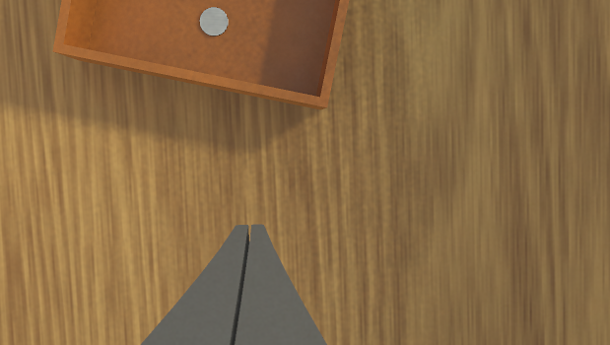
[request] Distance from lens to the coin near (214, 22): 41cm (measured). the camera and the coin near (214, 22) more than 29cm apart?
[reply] Yes
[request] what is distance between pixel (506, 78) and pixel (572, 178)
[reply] 9cm
